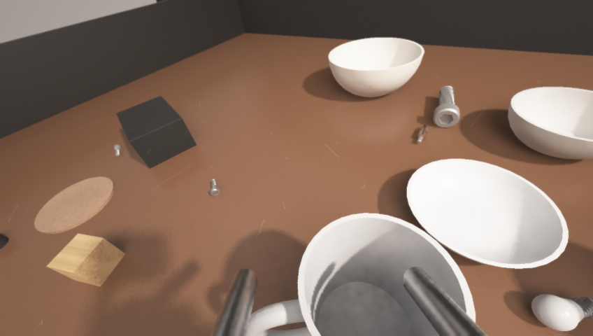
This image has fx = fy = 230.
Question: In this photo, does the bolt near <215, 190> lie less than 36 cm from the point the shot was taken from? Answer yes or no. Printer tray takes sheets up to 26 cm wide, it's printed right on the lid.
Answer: yes

